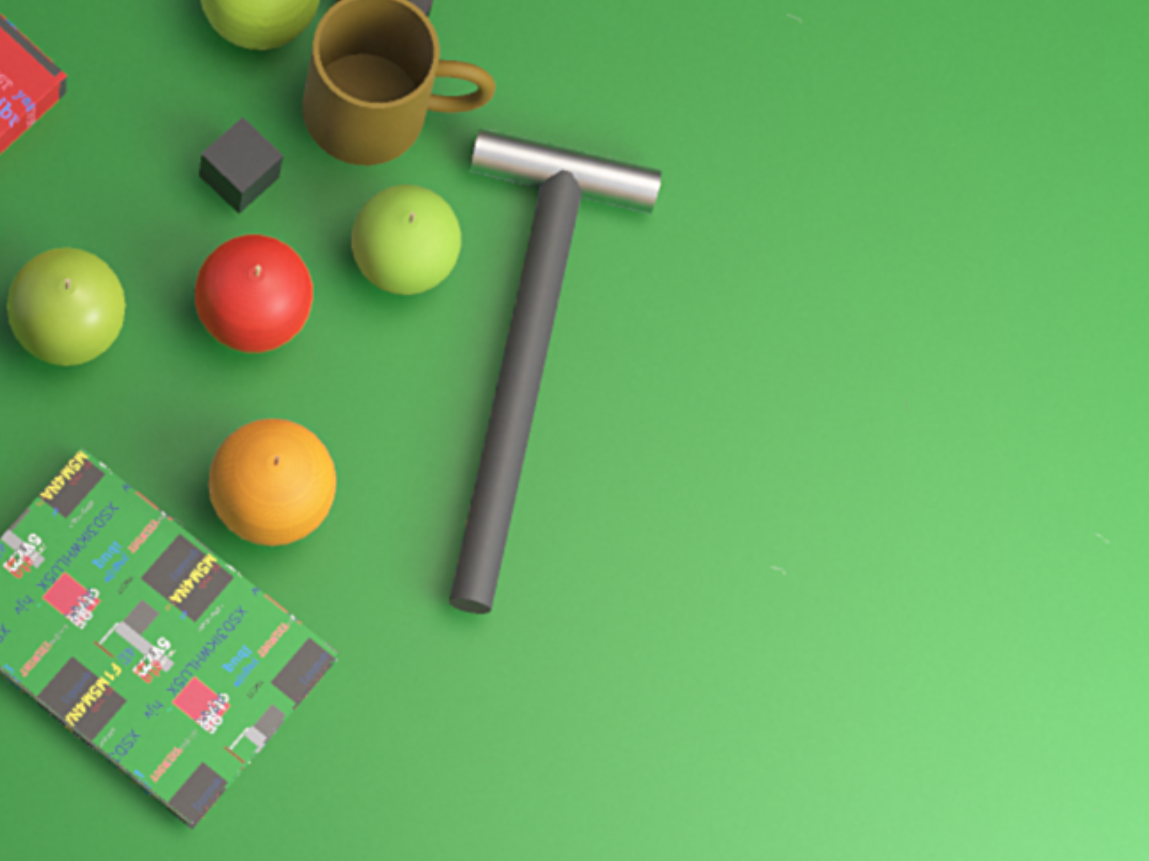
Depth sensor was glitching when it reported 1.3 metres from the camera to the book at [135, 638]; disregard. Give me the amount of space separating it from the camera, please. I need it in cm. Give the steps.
Physical span: about 18.9 cm
Opposite edges: (7, 531), (265, 741)
Apparent span = sqrt((265 - 7)^2 + (741 - 531)^2) = 333 px
Focal length: about 4420 px
Depth = focal length * physical span / apparent span = 4420 * 18.9 / 333 = 250.9 cm
